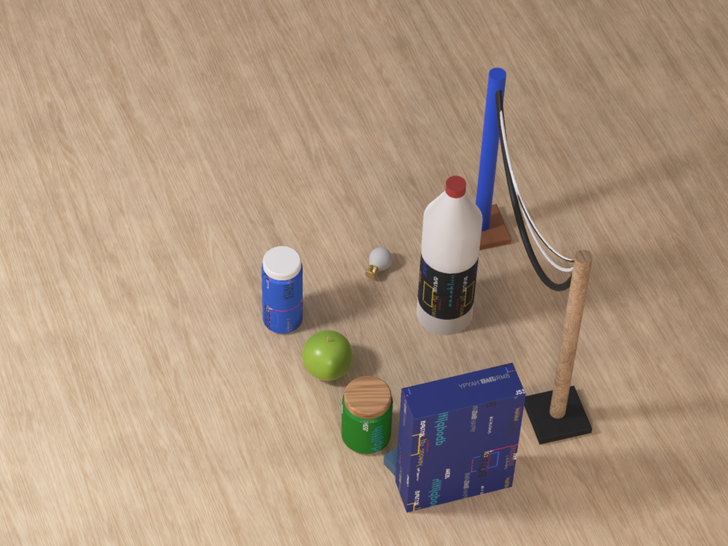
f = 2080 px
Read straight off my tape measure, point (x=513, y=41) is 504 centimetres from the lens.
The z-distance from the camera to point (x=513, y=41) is 504 centimetres.
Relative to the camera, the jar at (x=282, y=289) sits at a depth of 435 centimetres.
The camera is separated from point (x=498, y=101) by 429 centimetres.
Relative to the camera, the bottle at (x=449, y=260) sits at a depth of 428 centimetres.
